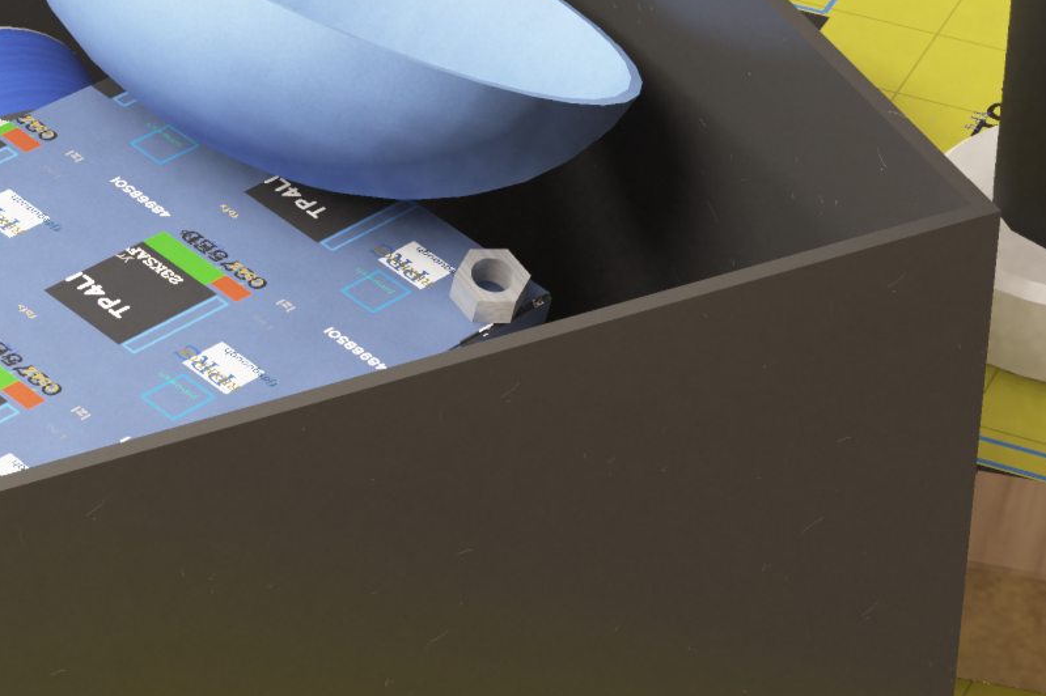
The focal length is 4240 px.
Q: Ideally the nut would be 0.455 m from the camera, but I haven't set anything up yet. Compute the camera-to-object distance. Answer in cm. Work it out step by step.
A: True size ≈ 1.7 cm
Edges: (459, 268), (520, 304)
Size in pixels = √((520 − 459)² + (304 − 268)²) = 71 px
Depth = focal length × true size / size in pixels = 4240 × 1.7 / 71 = 101.5 cm
